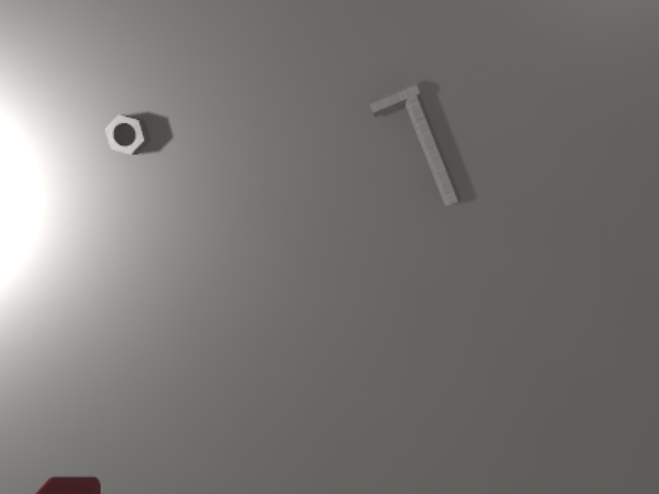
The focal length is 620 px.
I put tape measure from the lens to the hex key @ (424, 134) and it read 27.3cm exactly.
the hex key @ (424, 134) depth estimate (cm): 27.3
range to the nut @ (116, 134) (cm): 28.7
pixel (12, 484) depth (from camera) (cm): 32.7
